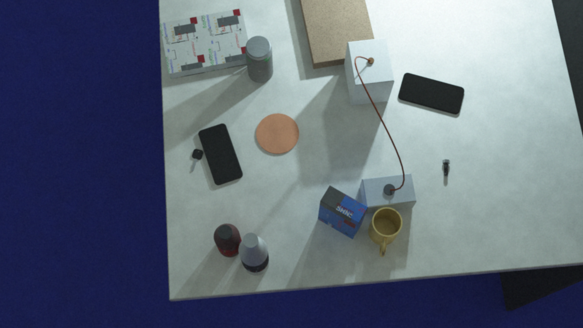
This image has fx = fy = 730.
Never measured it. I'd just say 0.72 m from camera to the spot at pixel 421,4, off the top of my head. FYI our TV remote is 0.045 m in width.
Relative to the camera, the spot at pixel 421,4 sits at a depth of 1.84 m.
